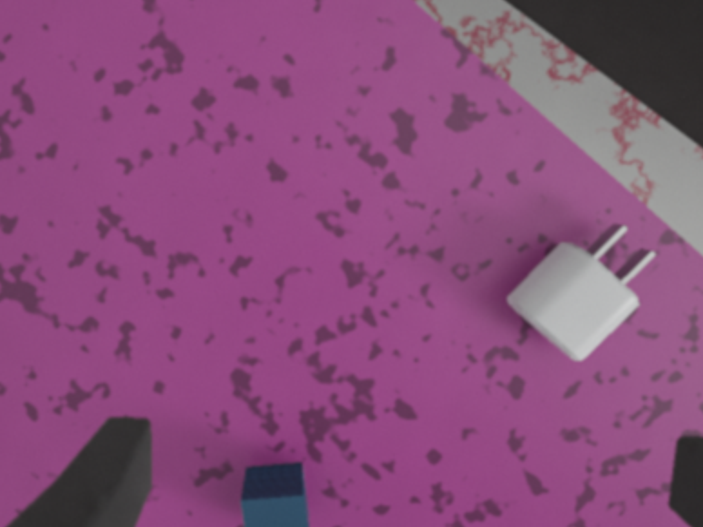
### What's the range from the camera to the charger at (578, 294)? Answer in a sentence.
That's 7.8 inches.

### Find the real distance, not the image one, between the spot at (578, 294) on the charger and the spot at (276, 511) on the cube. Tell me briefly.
About 4.9 inches, straight-line.

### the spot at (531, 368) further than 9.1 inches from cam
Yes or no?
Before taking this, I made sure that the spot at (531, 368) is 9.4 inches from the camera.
yes

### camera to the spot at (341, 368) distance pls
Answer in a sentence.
It's 9.1 inches away.

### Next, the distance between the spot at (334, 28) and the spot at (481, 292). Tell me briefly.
4.5 inches

